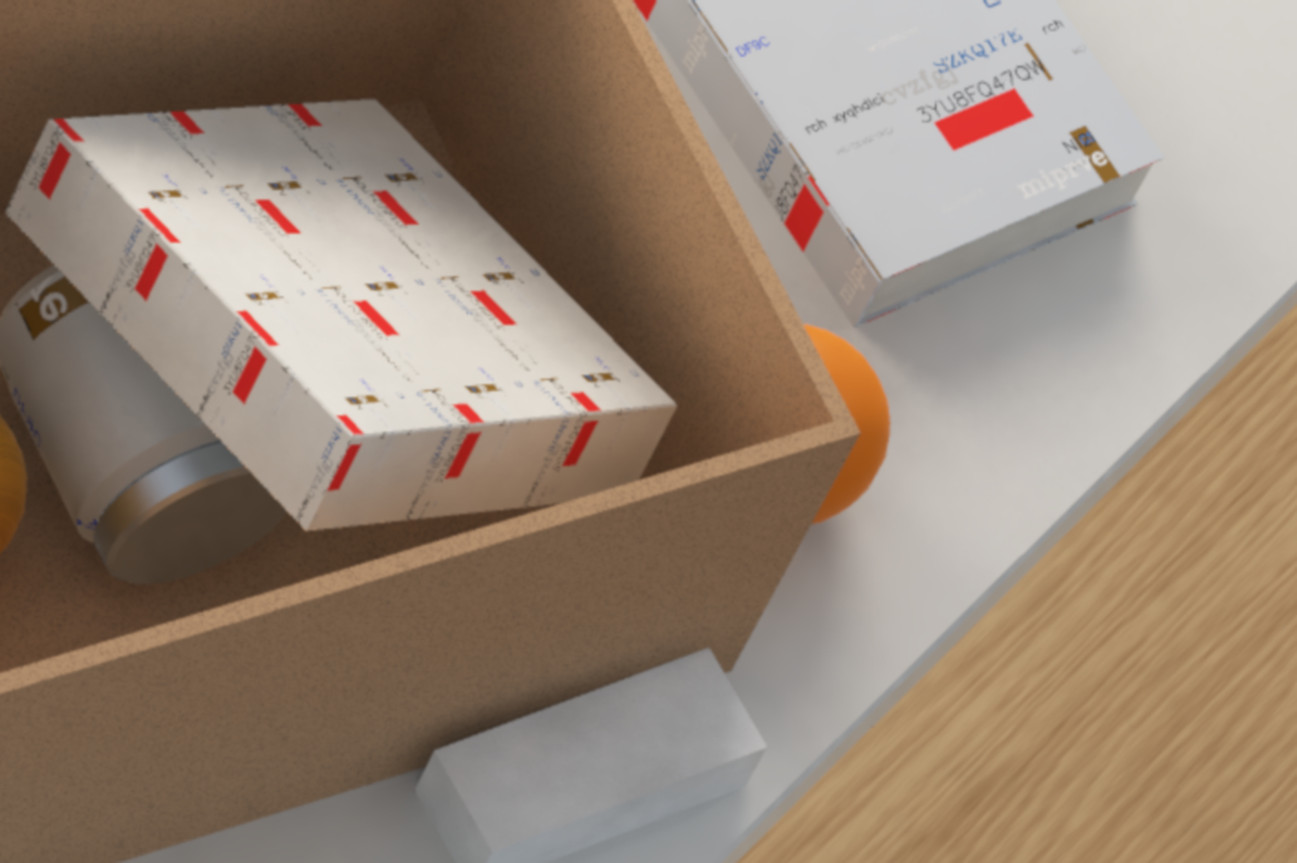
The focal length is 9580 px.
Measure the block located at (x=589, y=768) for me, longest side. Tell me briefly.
Probably 0.12 meters.

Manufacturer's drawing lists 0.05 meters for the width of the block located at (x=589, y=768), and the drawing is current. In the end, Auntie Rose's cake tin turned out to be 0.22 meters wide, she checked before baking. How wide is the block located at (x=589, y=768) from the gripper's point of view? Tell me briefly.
0.05 meters

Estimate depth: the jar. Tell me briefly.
3.36 meters.

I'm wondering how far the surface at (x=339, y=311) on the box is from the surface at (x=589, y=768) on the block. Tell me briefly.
0.2 meters

